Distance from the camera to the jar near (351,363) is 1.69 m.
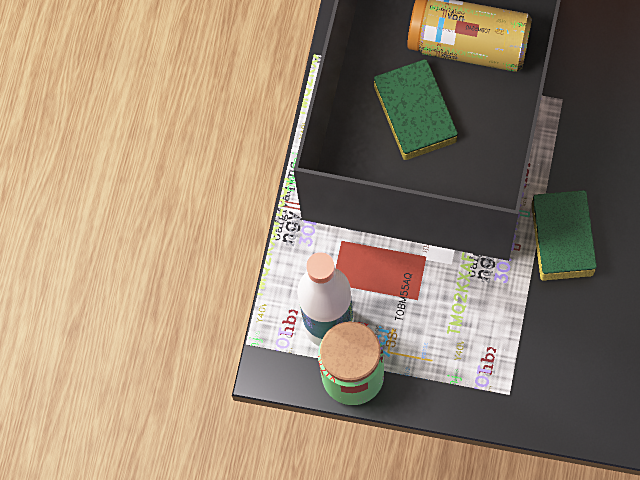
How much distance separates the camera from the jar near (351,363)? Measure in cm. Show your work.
Depth ≈ 169.0 cm (your figure)
Answer: 169.0 cm
